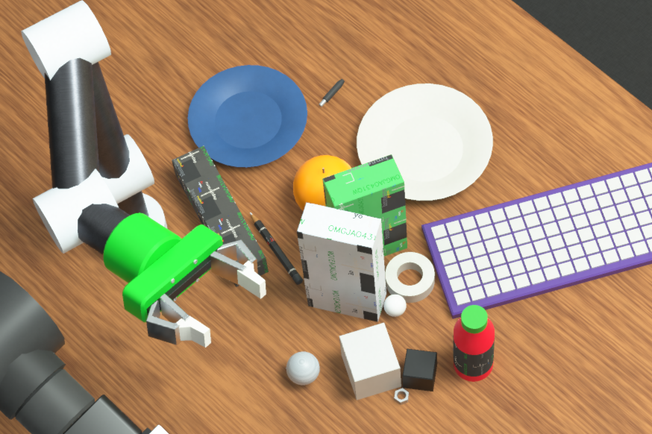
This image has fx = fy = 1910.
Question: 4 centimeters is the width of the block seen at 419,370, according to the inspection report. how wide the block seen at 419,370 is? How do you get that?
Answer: True size = 4.0 cm (given)
No estimate is needed, so the answer is 4.0 cm.
